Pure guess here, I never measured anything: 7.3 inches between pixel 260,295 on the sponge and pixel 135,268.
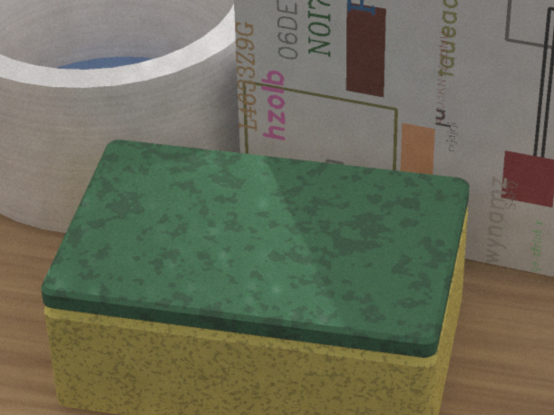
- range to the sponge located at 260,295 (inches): 15.3
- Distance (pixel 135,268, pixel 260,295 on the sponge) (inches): 1.2
